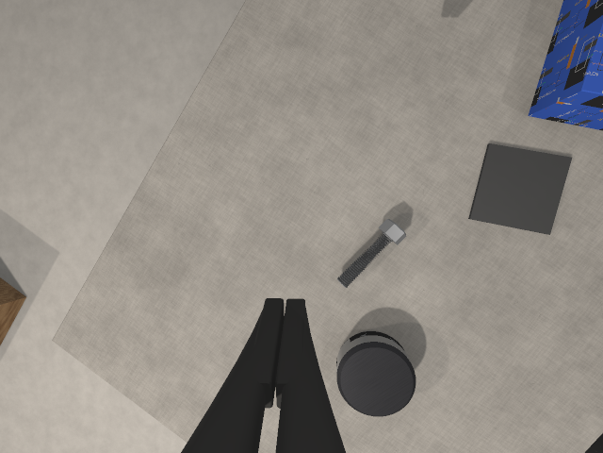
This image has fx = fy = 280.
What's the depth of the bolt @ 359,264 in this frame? Roughly 0.311 m
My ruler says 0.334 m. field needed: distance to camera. 0.334 m
